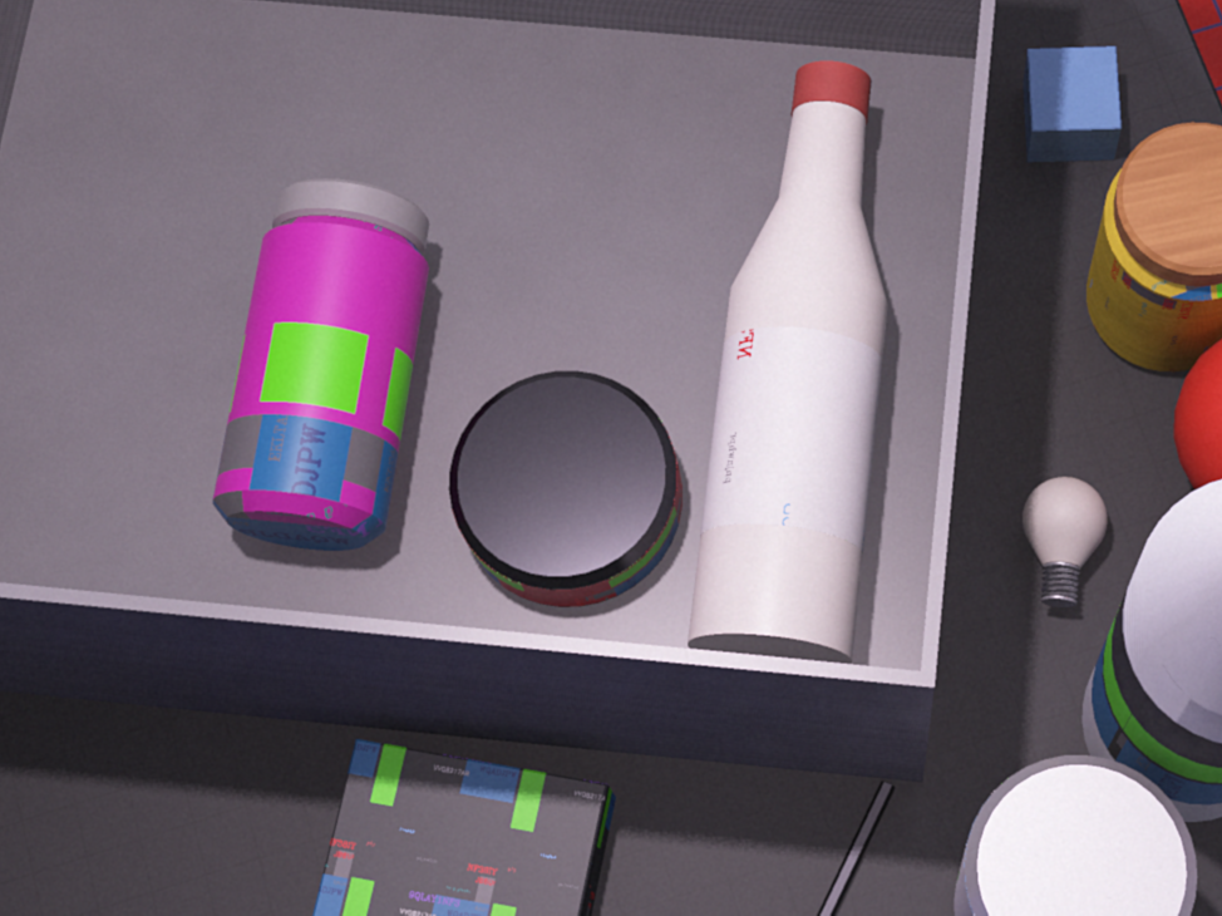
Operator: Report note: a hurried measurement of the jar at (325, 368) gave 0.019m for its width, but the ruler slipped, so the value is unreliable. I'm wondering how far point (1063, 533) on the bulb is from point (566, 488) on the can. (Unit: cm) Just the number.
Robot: 18.4
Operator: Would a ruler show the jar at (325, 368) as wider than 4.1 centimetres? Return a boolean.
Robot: True
